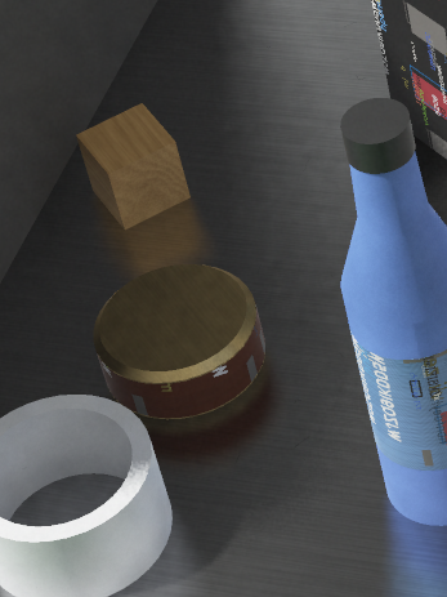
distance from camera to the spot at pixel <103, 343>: 54.3 inches
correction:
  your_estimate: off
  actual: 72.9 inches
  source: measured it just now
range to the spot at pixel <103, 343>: 72.9 inches
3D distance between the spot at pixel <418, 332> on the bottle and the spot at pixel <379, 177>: 4.3 inches
